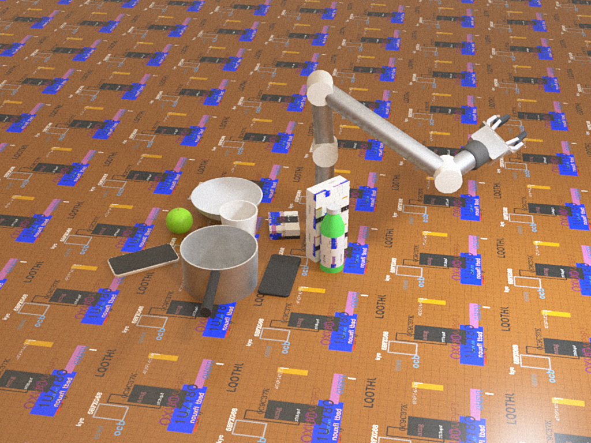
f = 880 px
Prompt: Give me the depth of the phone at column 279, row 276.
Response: 1.97 metres

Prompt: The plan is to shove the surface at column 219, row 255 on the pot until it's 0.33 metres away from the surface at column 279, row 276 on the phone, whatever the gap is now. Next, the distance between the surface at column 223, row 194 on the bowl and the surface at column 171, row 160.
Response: 0.26 metres

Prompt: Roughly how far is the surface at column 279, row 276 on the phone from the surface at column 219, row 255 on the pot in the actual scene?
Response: 0.16 metres

